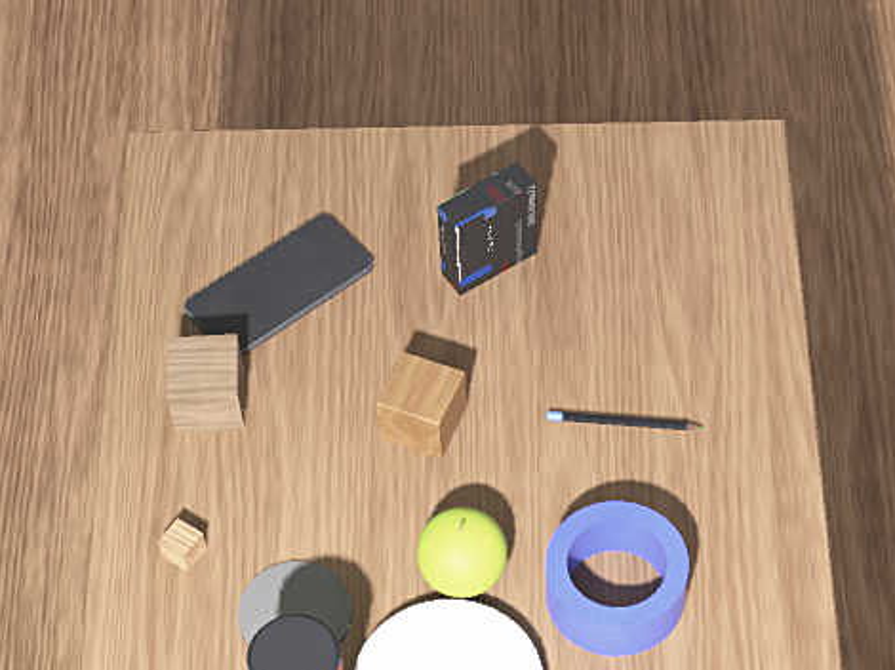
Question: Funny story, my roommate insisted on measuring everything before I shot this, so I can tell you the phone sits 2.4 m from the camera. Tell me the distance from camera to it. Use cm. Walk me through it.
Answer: Distance from the camera = 240.0 cm, as given
There's nothing to calculate: the depth is 240.0 cm.
